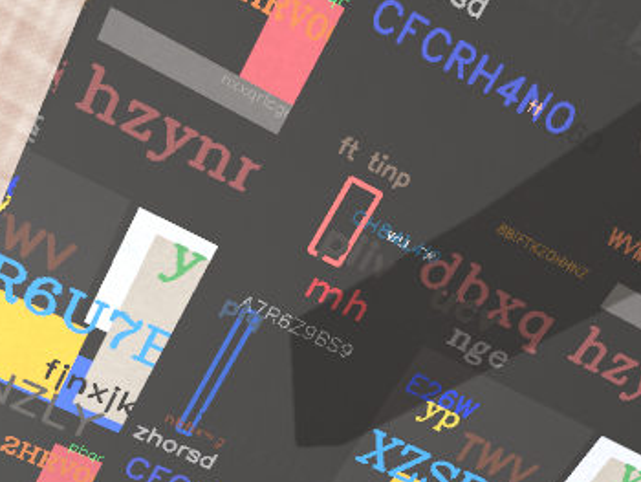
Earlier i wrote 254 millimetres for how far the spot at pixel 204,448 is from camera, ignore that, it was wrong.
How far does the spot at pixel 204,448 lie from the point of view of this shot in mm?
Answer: 129
